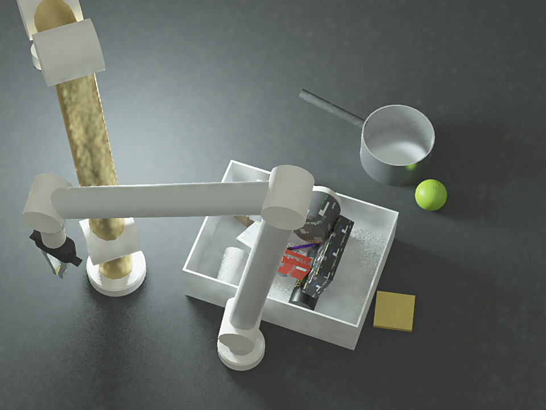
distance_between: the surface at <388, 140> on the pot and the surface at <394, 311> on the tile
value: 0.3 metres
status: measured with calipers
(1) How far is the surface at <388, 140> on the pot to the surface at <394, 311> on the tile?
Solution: The direct distance between the surface at <388, 140> on the pot and the surface at <394, 311> on the tile works out to 0.3 metres.
